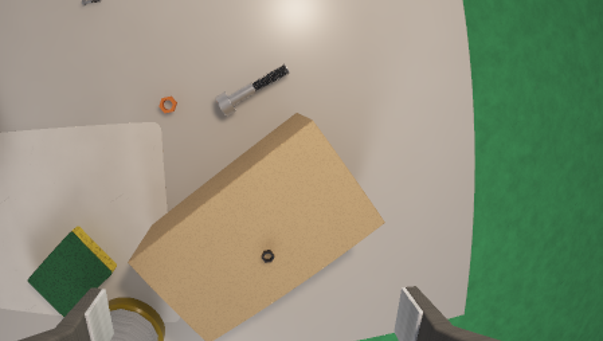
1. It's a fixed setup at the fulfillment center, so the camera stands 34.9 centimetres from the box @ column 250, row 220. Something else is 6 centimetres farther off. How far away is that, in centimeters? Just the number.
40.9
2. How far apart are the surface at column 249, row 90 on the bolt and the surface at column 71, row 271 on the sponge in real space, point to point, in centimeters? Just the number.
32.2
